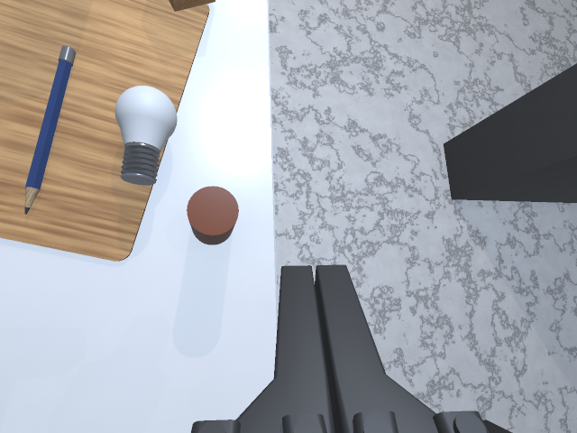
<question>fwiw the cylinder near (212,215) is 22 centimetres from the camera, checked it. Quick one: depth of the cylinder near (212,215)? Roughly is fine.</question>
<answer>22 centimetres.</answer>
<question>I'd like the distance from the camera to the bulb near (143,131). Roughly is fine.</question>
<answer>24 centimetres.</answer>
